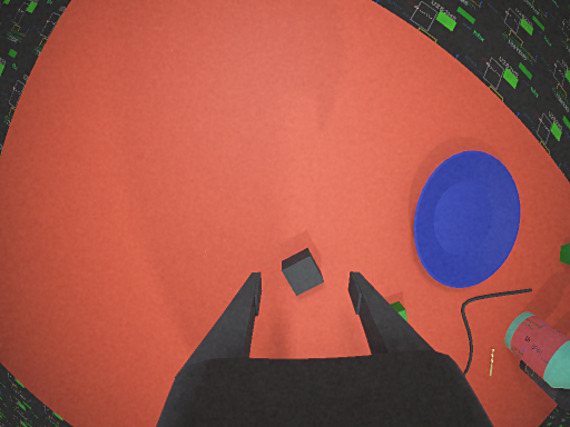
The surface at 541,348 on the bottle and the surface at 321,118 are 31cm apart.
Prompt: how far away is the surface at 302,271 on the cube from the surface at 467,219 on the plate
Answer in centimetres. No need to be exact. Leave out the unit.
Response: 15

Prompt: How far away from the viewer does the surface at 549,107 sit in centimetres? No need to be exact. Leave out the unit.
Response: 64

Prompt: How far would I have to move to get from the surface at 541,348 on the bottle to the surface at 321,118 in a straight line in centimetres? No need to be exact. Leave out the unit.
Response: 31

